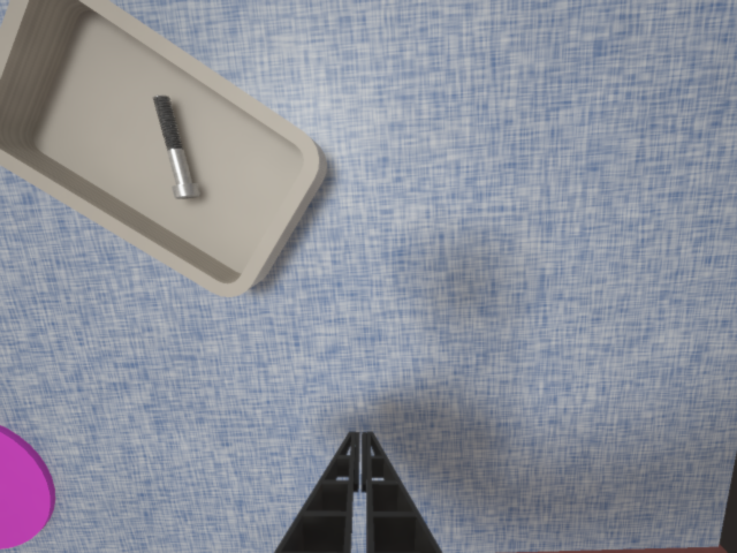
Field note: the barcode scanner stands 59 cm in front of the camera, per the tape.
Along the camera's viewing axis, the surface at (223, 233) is 19 cm out.
